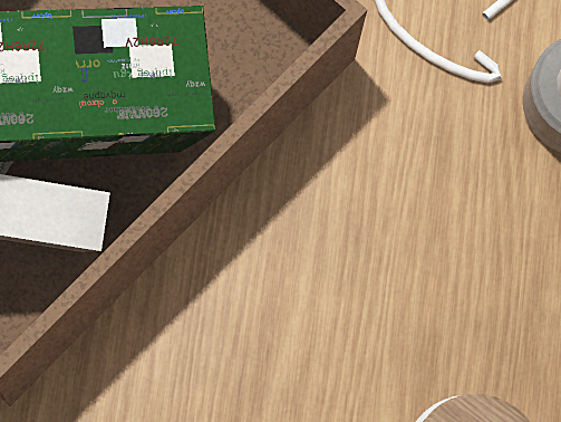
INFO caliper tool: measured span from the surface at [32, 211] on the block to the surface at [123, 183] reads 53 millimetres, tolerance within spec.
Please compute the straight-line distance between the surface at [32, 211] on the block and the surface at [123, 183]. 53 millimetres
